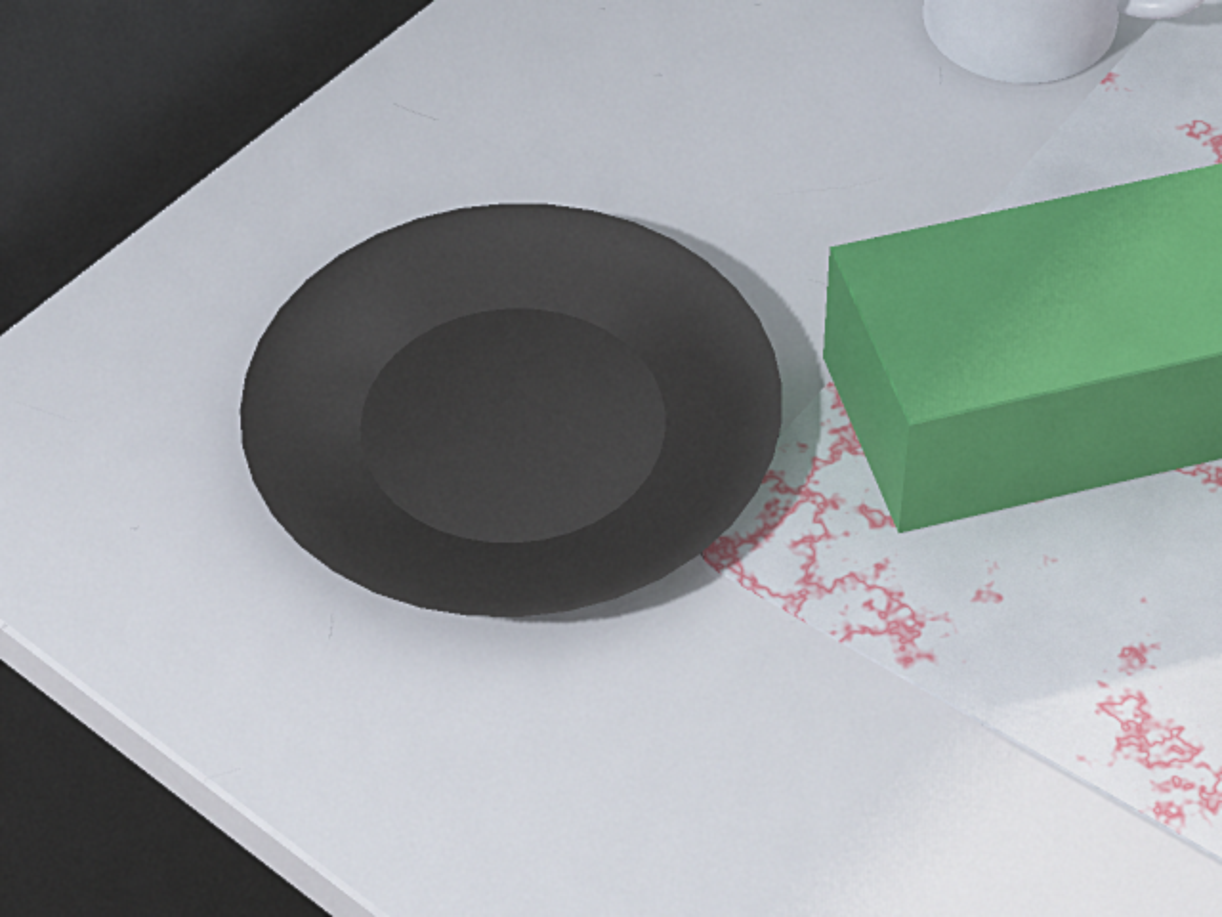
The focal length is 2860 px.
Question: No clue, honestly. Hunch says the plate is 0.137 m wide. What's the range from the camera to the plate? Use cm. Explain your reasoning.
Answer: Physical span: about 19.2 cm
Edge pixels: (241, 409), (781, 409)
Apparent span = 781 - 241 = 540 px
Depth = focal length * physical span / apparent span = 2860 * 19.2 / 540 = 101.7 cm
